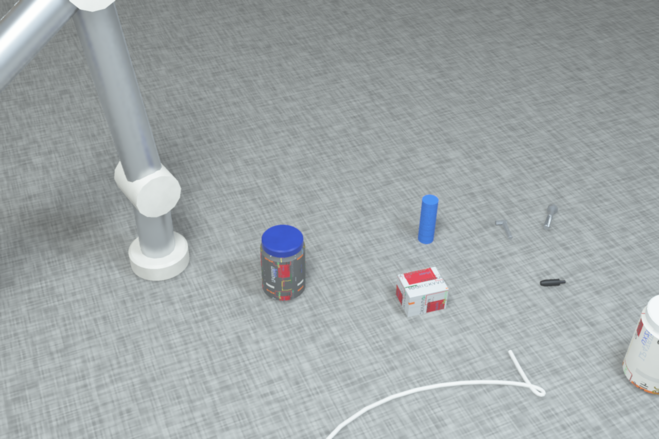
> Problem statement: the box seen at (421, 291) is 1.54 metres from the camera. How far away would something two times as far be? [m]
3.08 m
